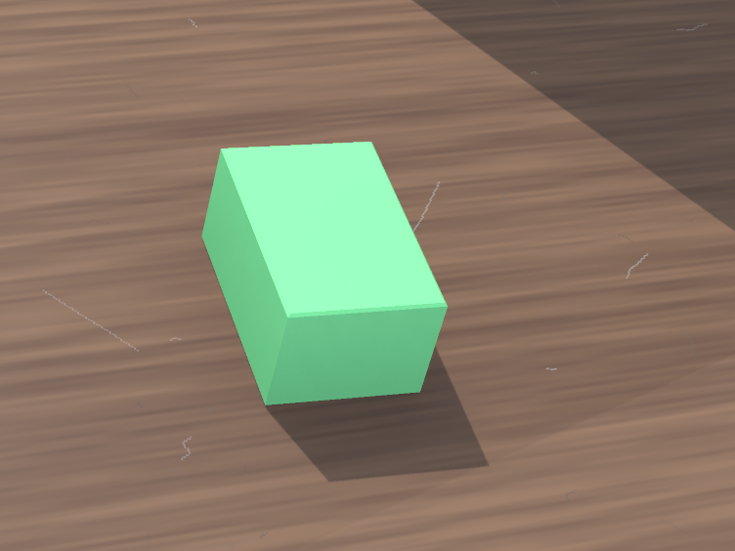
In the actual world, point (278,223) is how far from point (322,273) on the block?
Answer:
approximately 14 mm
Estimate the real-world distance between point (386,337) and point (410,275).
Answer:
approximately 12 mm
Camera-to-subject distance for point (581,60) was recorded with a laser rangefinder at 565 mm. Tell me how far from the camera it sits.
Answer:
565 mm
